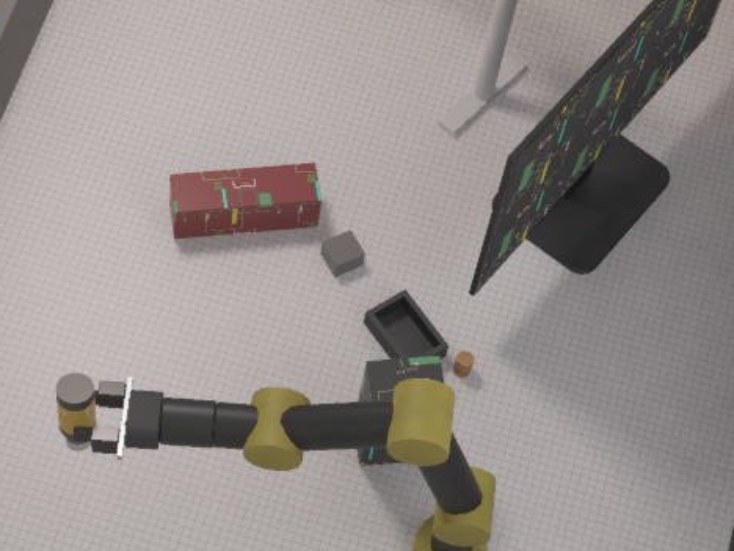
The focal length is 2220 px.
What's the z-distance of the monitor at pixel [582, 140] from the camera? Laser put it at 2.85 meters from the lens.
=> The camera is 2.85 meters from the monitor at pixel [582, 140].
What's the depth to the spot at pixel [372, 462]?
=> The depth is 2.85 meters.
